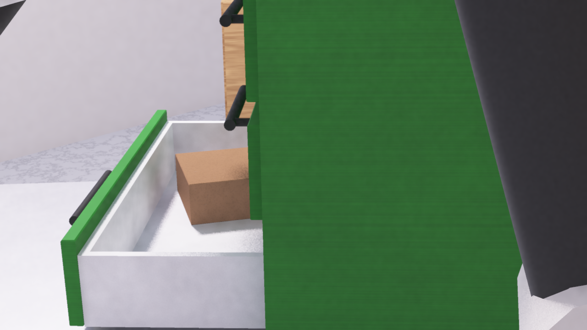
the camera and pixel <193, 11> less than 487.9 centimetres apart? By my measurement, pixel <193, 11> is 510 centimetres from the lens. No
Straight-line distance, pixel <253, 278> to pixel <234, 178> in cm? 26
